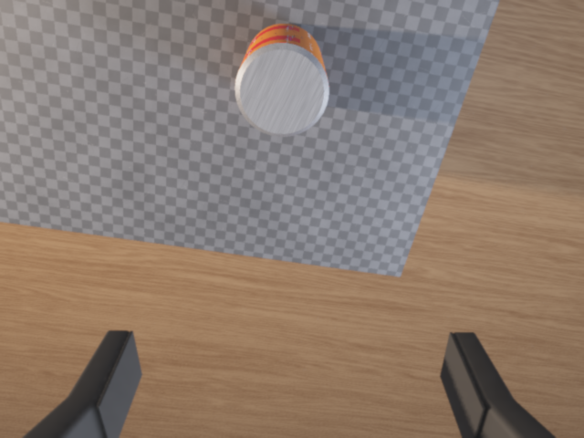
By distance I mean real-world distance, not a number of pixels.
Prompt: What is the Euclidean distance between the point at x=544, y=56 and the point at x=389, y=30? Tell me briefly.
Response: It's about 113.1 cm.

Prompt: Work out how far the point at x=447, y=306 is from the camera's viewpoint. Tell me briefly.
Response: 180.7 cm, roughly.

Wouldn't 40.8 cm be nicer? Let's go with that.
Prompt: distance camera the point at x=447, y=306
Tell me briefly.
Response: It's roughly 180.7 cm from the lens.

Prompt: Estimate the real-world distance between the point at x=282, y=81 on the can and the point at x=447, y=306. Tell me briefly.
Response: That's roughly 163.8 cm.

